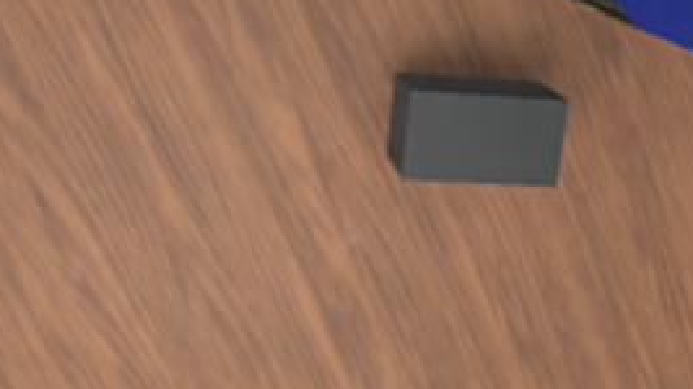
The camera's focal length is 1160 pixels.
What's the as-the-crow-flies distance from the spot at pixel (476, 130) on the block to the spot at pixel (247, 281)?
4.7 inches
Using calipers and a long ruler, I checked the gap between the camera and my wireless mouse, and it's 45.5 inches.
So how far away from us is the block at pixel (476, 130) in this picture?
17.6 inches
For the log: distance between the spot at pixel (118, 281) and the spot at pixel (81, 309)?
0.8 inches
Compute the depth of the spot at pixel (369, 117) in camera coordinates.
18.9 inches
